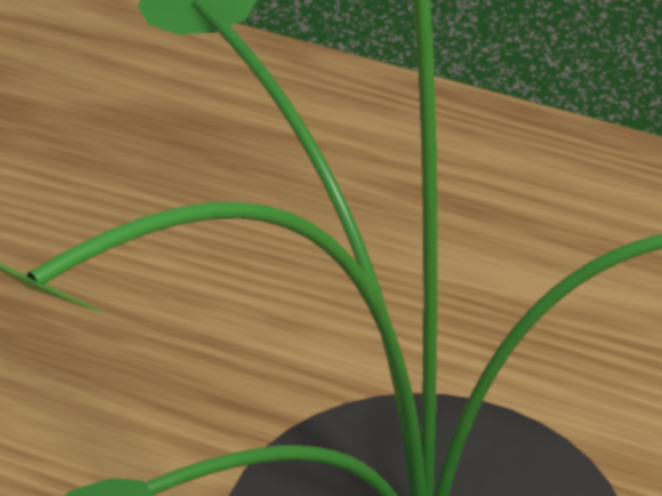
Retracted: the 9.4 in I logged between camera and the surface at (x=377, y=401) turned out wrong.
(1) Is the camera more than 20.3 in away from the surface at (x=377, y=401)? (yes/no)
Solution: Yes.
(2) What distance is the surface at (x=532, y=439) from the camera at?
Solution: The depth is 27.8 in.
